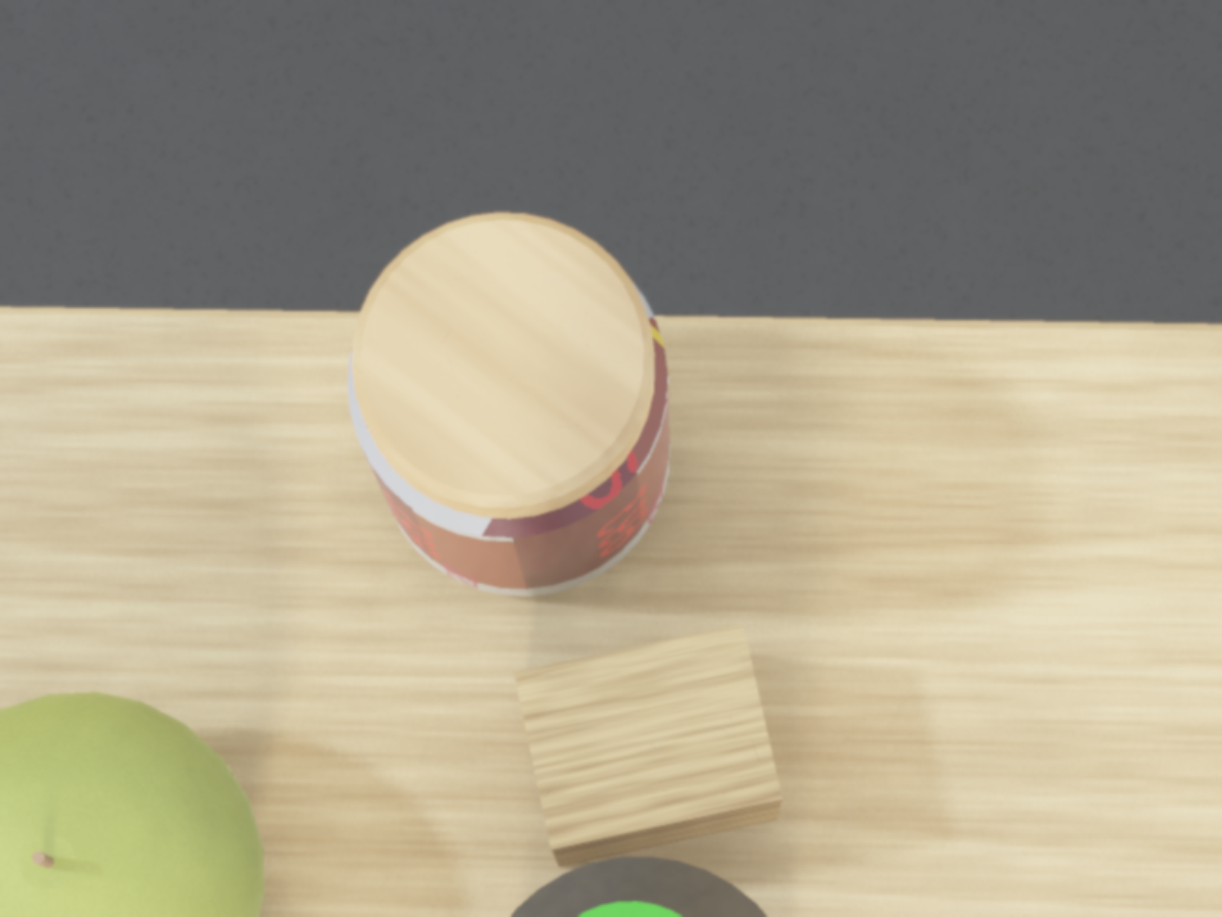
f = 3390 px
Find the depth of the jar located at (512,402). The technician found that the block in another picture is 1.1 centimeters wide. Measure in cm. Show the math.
True span ≈ 6.3 cm
Endpoints: (350, 408), (668, 400)
Span in pixels = sqrt((668 - 350)^2 + (408 - 400)^2) = 318 px
Depth = focal length * true span / span in pixels = 3390 * 6.3 / 318 = 67.2 cm
